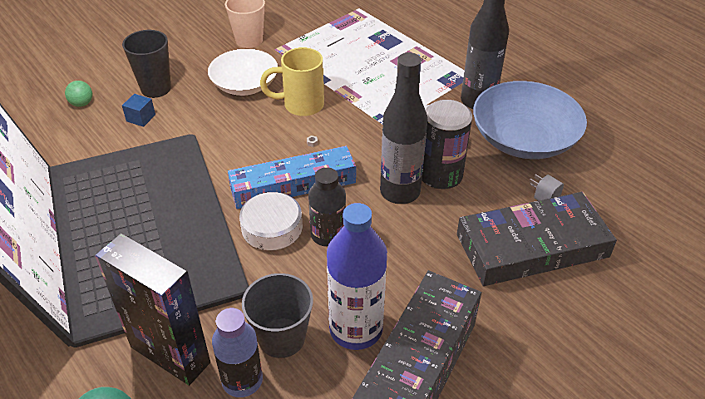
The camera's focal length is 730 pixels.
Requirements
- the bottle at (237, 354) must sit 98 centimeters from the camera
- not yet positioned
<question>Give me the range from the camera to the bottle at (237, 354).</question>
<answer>77.9 centimeters</answer>
